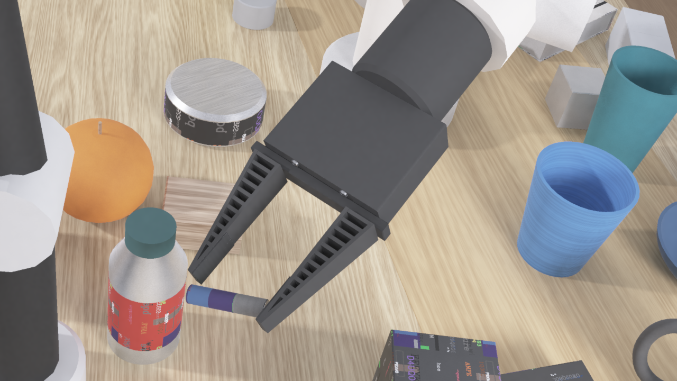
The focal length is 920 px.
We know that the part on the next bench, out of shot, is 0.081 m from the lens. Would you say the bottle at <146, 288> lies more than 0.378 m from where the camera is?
Yes.
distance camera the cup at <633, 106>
0.768 m.
